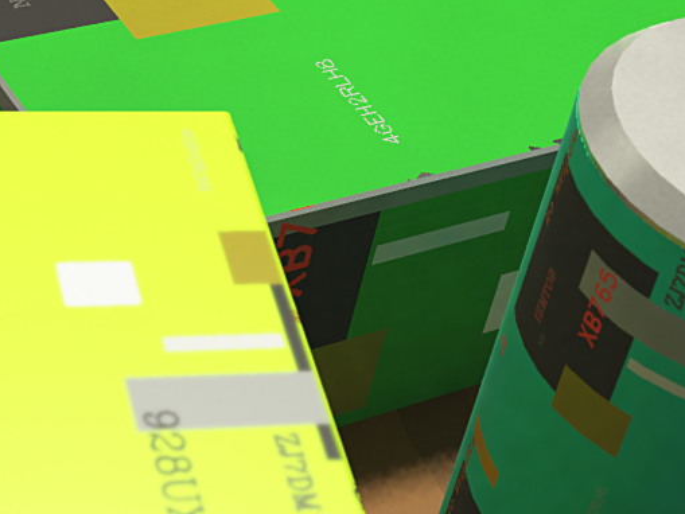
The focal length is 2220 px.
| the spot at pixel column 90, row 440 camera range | 8.5 inches |
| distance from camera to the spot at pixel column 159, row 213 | 9.6 inches |
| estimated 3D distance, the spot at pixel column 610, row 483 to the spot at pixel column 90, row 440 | 5.6 inches |
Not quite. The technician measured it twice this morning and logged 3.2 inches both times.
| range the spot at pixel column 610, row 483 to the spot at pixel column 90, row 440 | 3.2 inches |
